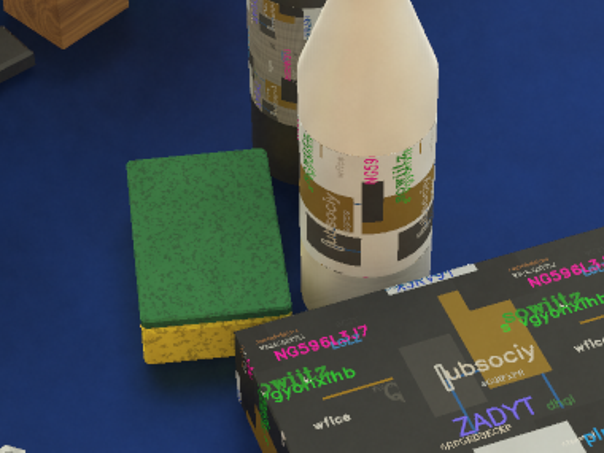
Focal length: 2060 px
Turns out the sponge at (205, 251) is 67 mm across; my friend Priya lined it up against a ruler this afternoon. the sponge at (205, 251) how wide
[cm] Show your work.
Actual span = 6.7 cm (from the question)
So the width is 6.7 cm.
